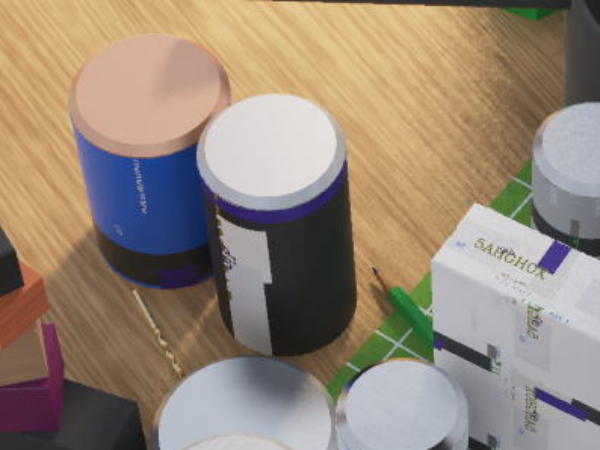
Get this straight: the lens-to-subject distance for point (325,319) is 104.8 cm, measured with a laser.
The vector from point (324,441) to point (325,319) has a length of 6.8 cm.
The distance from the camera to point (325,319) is 104.8 cm.
